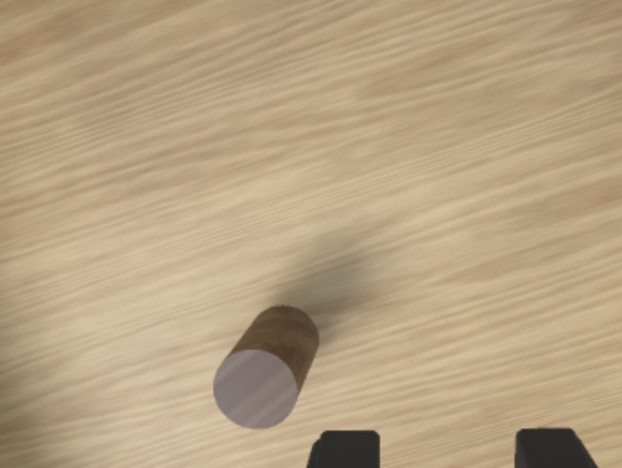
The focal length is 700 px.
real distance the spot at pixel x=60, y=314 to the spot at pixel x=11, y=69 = 0.08 metres
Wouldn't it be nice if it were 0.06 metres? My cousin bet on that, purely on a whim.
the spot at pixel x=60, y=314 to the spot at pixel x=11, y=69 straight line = 0.08 metres
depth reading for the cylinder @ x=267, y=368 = 0.19 metres
